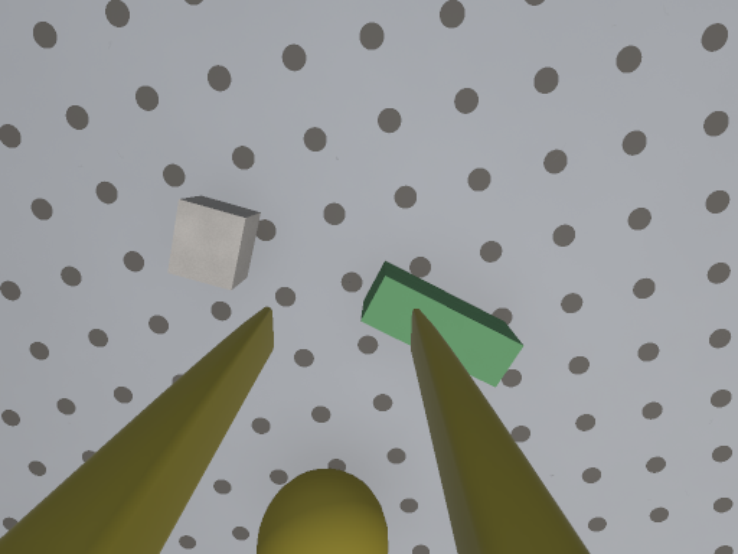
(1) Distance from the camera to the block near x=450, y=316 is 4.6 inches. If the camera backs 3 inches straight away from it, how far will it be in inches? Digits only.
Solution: 7.6
